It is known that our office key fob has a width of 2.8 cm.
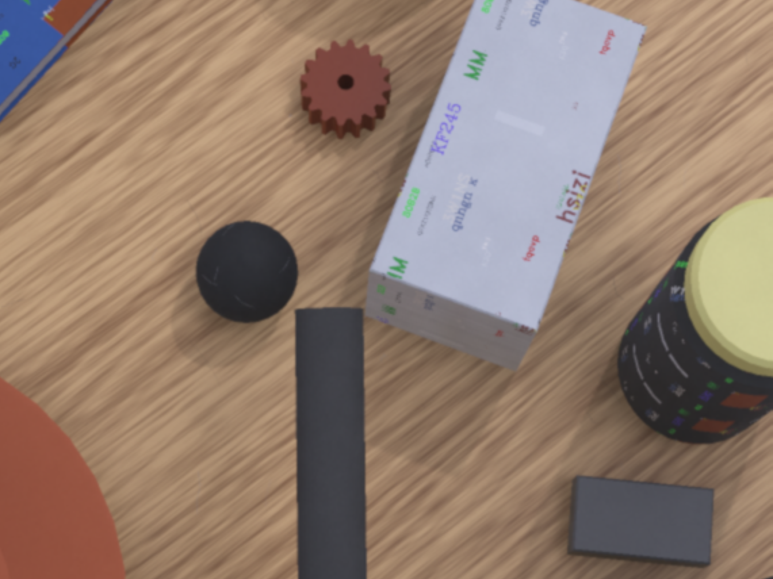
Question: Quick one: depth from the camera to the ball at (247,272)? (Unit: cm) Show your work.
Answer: True size ≈ 3.9 cm
Edge pixels: (195, 271), (297, 271)
Size in the image = 297 - 195 = 102 px
Focal length ≈ 1800 px
Distance = focal length × true size / size in the image = 1800 × 3.9 / 102 = 68.8 cm
